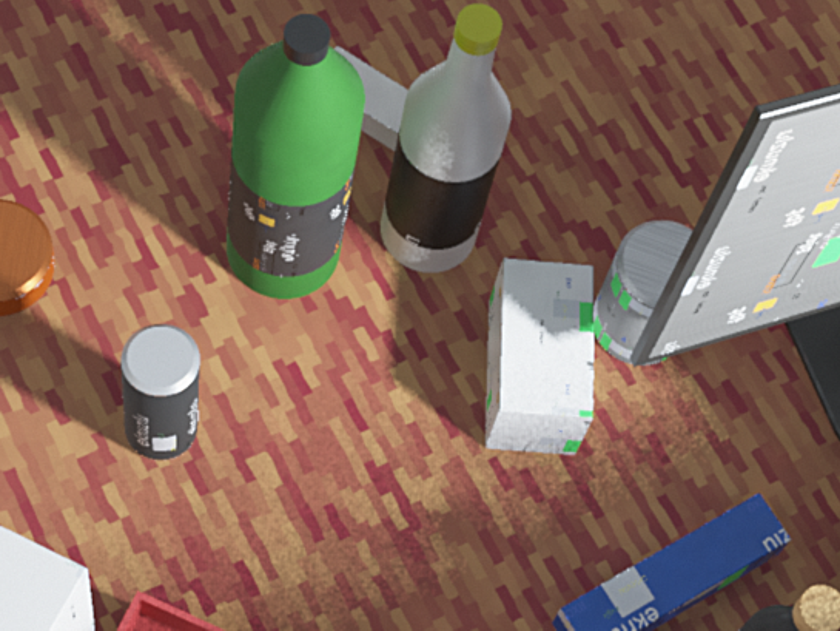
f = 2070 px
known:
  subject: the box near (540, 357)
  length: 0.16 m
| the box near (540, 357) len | 0.16 m. |
